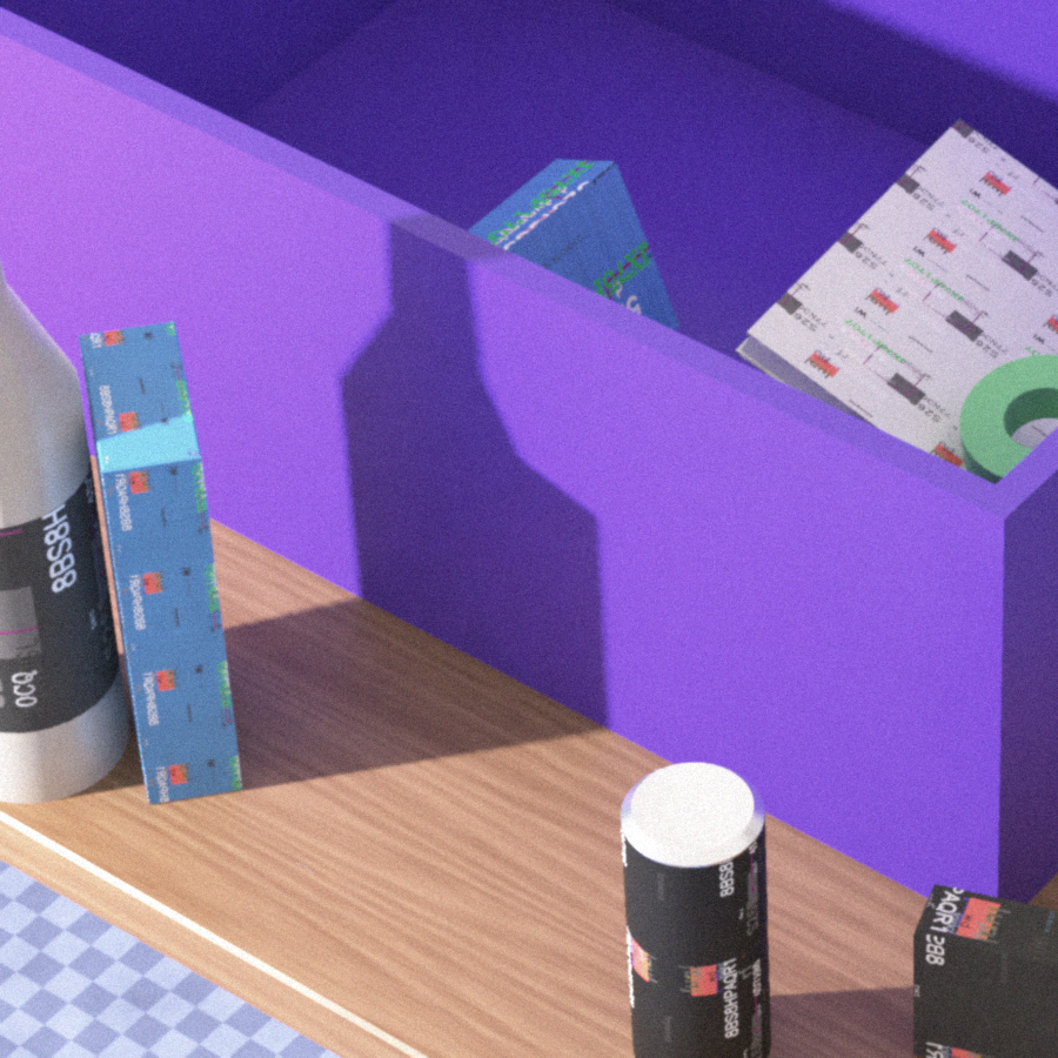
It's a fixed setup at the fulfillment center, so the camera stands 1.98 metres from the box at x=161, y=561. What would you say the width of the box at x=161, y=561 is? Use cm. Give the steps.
Depth = 198.0 cm (given)
Edge pixels: (111, 569), (213, 555)
Apparent size = √((213 − 111)² + (569 − 555)²) = 103 px
Focal length ≈ 5110 px
Physical size = depth × apparent size / focal length = 198.0 × 103 / 5110 = 4.0 cm
